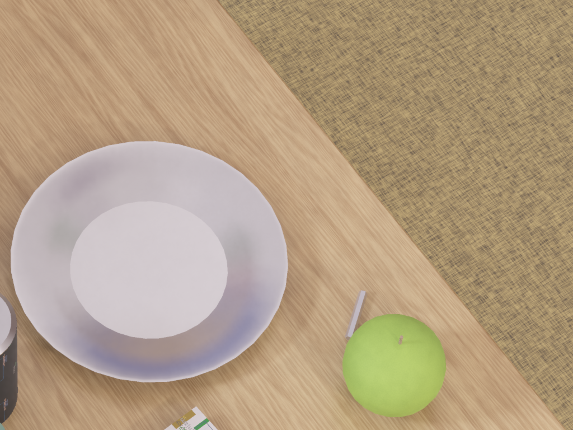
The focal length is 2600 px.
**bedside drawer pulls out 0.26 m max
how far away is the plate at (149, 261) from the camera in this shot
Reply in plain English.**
Looks like 2.06 m.

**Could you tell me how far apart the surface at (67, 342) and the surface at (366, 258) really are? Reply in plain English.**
Somewhere around 0.25 m.

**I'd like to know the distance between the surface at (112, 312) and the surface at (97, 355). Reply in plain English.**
Roughly 0.05 m.

